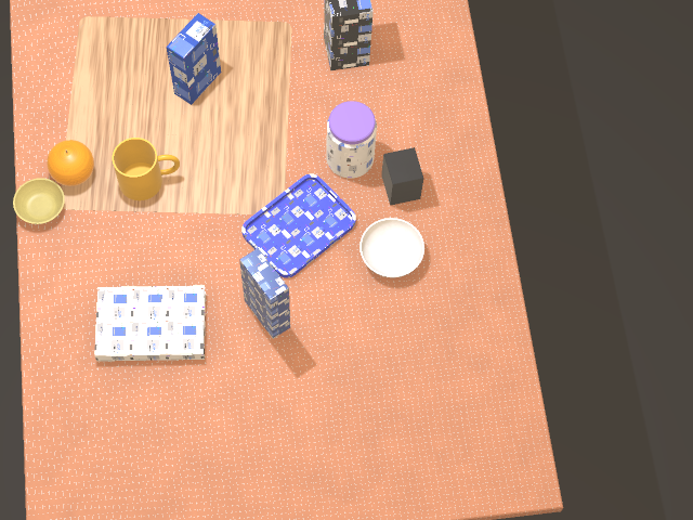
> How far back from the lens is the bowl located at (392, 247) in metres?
2.46
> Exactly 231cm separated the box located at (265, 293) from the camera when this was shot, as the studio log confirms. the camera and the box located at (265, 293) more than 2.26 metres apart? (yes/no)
yes
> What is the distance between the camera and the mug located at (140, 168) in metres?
2.6
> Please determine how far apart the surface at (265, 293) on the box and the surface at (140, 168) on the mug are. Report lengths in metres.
0.45
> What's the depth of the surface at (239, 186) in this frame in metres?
2.6
